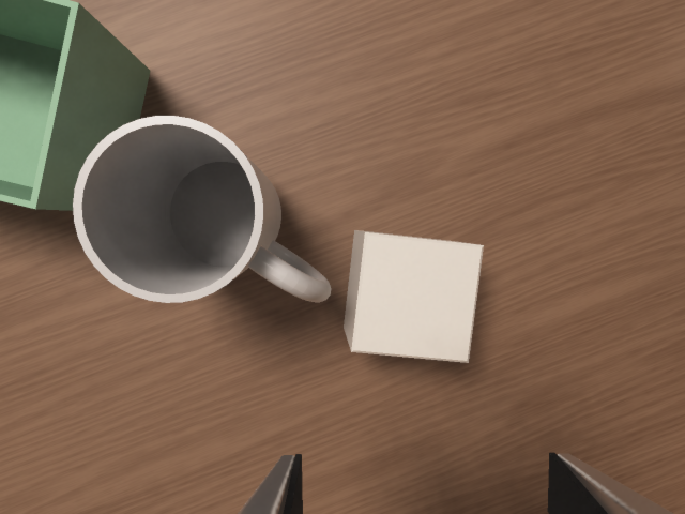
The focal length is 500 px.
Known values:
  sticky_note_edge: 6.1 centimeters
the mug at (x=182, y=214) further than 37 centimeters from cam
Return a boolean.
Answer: false
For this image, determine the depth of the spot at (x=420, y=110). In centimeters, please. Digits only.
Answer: 29
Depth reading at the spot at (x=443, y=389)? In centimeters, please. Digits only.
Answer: 30.3
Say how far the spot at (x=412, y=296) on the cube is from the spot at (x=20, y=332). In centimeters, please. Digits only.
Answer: 22.3
